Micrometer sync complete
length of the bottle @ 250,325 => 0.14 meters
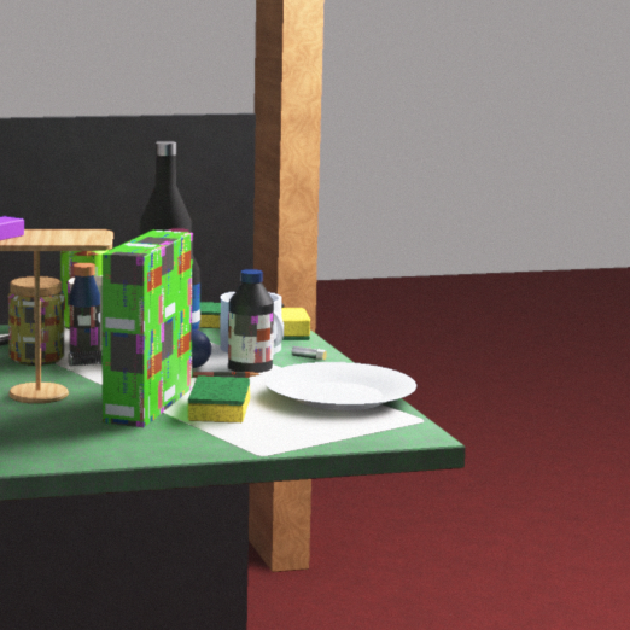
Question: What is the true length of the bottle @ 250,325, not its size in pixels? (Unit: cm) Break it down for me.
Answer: True size ≈ 14.0 cm (given)
No estimate is needed, so the answer is 14.0 cm.
